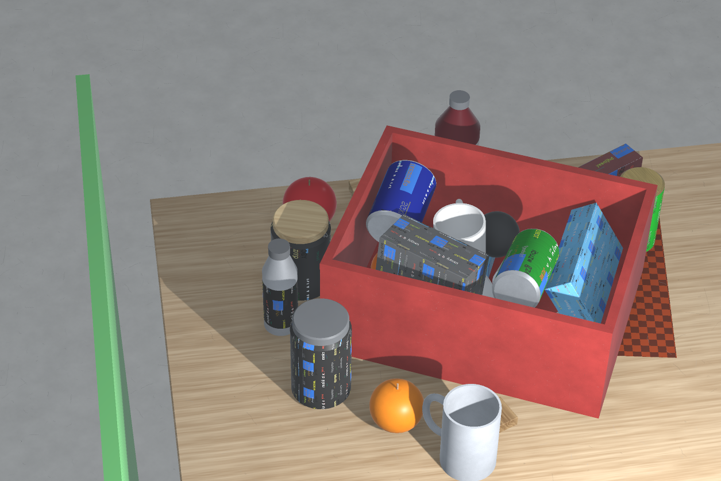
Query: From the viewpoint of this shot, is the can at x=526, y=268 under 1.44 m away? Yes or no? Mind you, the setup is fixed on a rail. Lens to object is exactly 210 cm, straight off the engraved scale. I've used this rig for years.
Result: No
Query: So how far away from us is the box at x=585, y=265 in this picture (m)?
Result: 2.19
